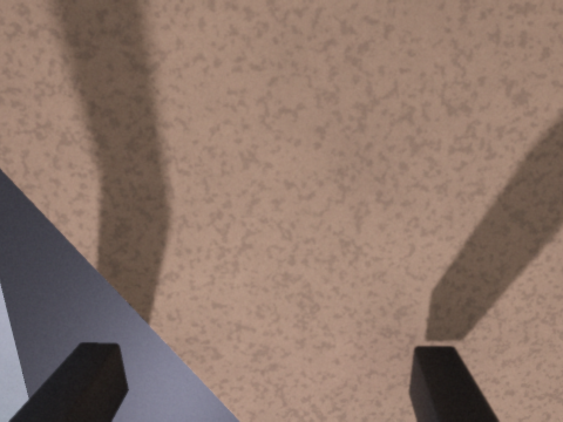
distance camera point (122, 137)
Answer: 8.4 cm
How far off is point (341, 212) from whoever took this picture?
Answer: 8.8 cm
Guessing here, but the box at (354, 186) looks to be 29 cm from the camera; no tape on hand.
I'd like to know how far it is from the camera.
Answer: 8.6 cm
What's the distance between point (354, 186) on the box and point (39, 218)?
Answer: 13.6 cm
